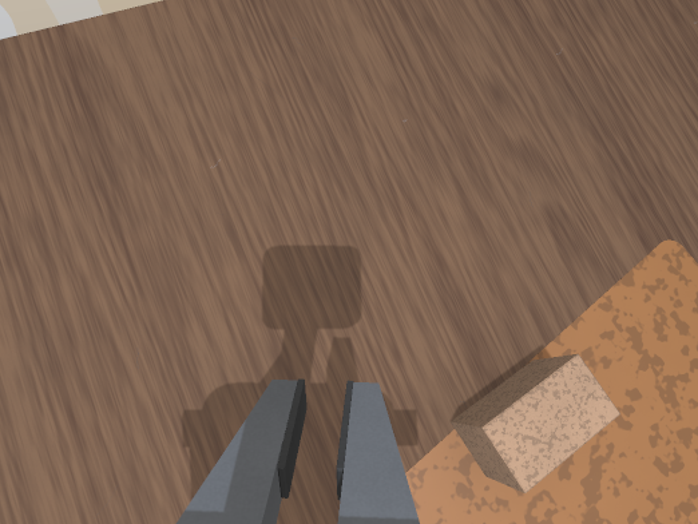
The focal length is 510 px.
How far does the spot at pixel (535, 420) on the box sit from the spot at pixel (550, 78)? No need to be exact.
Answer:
The straight-line distance between the spot at pixel (535, 420) on the box and the spot at pixel (550, 78) is 24 cm.
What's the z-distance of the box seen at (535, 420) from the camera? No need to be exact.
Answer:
The box seen at (535, 420) sits 24 cm from the camera.
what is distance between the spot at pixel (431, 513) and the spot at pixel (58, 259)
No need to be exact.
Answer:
The segment joining the spot at pixel (431, 513) and the spot at pixel (58, 259) has a length of 25 cm.
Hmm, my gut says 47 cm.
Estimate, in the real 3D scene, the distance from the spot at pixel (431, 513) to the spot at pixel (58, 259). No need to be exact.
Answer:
The segment joining the spot at pixel (431, 513) and the spot at pixel (58, 259) has a length of 25 cm.
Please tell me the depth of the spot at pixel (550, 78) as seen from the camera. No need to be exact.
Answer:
The depth of the spot at pixel (550, 78) is 36 cm.
